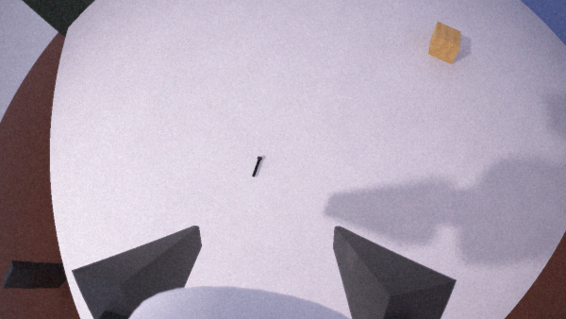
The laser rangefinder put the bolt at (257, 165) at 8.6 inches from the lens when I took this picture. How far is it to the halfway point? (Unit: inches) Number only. 4.3
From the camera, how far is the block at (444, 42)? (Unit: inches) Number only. 7.6
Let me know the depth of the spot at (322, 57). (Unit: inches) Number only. 9.7
